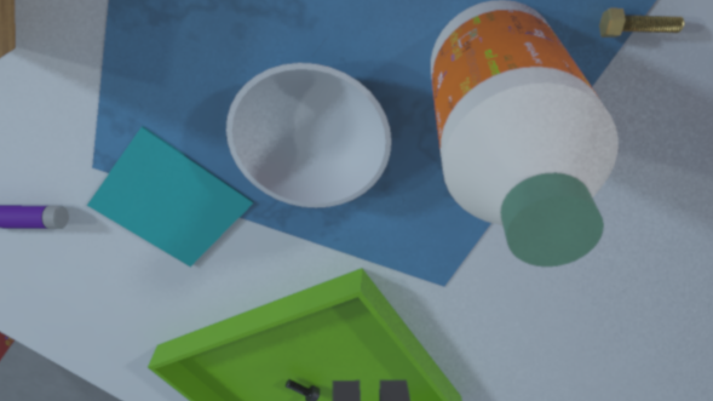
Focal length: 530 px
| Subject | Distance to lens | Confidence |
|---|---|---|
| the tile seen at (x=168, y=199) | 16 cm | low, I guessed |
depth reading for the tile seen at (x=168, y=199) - 35 cm.
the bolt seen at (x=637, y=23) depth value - 26 cm.
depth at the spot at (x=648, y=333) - 40 cm.
